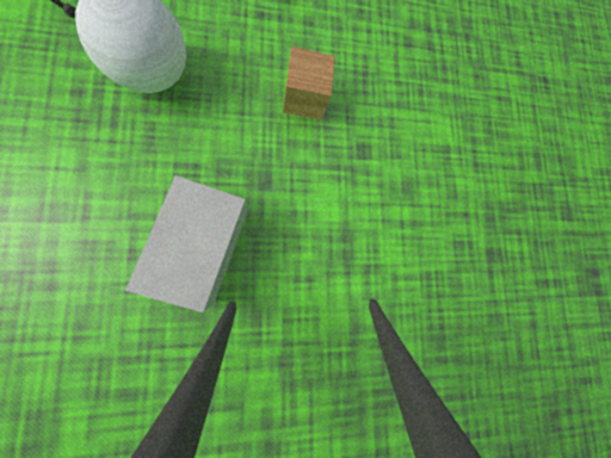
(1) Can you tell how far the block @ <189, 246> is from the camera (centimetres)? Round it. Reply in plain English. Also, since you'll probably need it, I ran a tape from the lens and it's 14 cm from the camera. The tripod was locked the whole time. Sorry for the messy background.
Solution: According to the information above, 14 cm.
